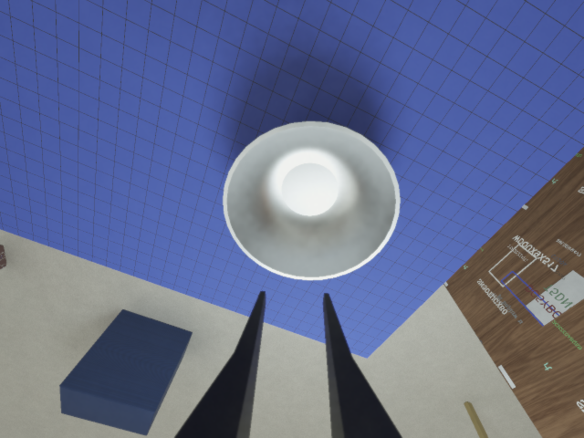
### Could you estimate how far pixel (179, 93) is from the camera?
8.4 inches

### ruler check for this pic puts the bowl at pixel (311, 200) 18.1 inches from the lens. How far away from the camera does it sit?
18.1 inches

